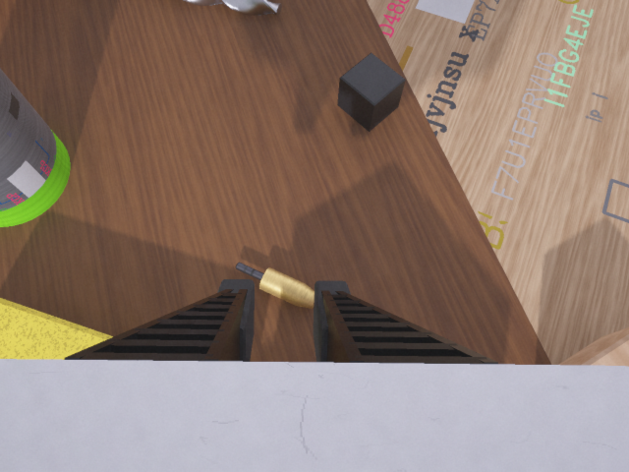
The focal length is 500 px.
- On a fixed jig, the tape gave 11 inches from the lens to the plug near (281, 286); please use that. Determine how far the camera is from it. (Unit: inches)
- 11 inches
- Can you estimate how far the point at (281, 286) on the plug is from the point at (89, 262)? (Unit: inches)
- 4.7 inches
